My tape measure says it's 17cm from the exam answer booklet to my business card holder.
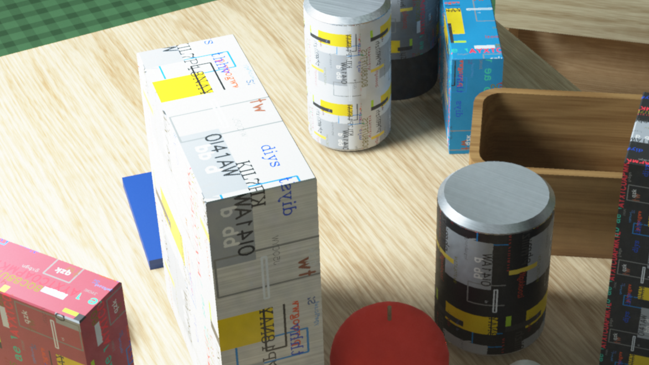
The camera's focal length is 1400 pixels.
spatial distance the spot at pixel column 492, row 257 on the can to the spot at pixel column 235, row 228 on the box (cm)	19
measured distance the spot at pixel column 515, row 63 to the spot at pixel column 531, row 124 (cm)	16
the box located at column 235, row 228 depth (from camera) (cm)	75
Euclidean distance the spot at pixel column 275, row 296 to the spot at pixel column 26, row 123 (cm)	44
